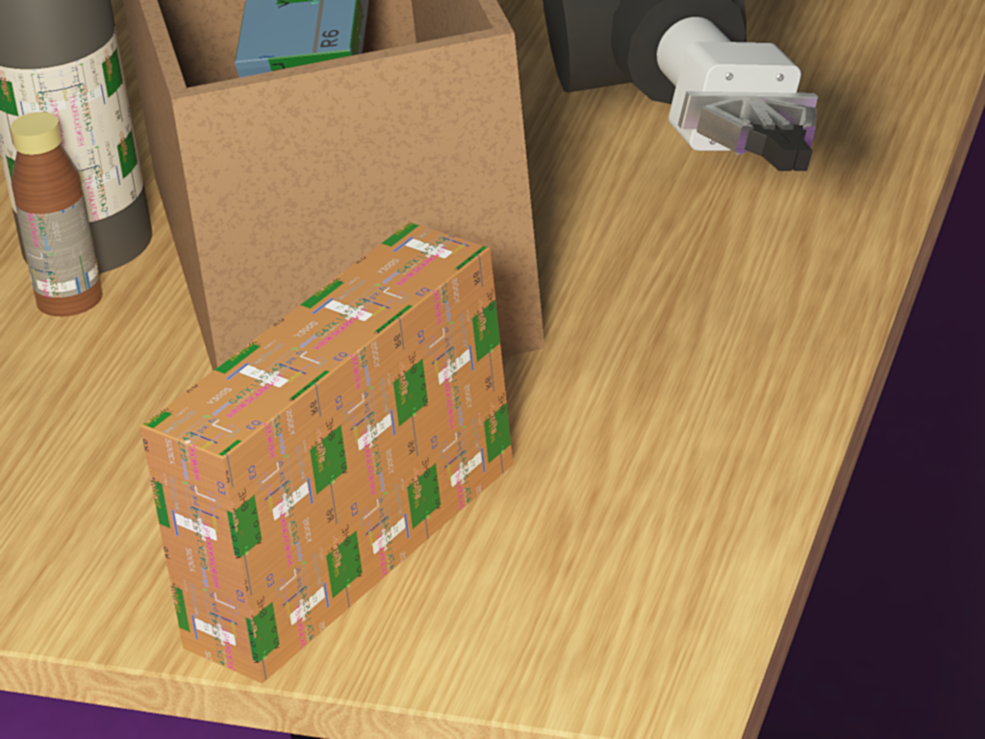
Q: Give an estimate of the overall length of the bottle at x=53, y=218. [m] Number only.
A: 0.14
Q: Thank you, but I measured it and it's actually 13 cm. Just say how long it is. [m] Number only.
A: 0.13
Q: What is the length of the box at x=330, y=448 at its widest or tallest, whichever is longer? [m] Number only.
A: 0.23
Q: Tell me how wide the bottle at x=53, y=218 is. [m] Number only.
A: 0.04
